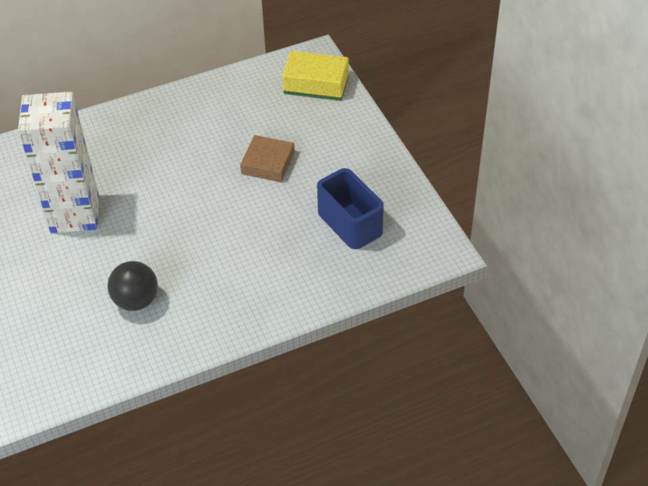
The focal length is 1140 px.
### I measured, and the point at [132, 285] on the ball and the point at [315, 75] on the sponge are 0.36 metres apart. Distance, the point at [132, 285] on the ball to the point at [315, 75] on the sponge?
0.36 metres

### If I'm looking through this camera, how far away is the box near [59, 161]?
About 1.13 metres

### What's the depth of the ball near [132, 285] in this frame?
About 1.1 metres

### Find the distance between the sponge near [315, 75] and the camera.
About 1.31 metres

